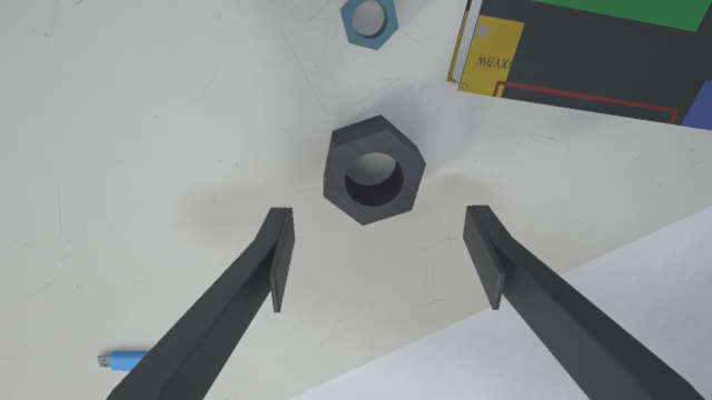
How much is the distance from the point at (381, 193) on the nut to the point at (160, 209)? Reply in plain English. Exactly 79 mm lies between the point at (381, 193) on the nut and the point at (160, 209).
Straight-line distance, the point at (381, 193) on the nut to the point at (160, 209): 79 mm.
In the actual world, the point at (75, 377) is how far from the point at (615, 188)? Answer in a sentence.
The 3D distance between the point at (75, 377) and the point at (615, 188) comes to 239 mm.
